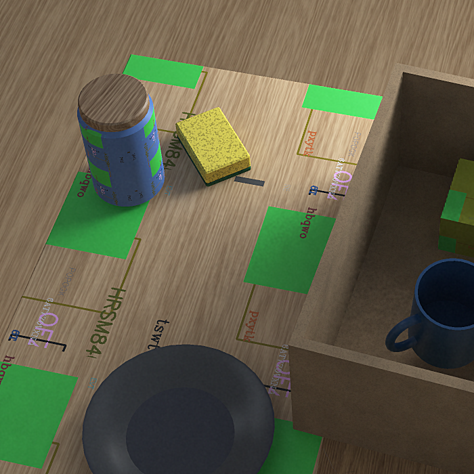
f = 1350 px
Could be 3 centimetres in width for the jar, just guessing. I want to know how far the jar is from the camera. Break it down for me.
Real size ≈ 8.6 cm
Endpoints: (84, 148), (157, 131)
Size in the image = √((157 - 84)² + (148 - 131)²) = 75 px
Distance from the camera = focal length · real size / size in the image = 1350 · 8.6 / 75 = 154.8 cm
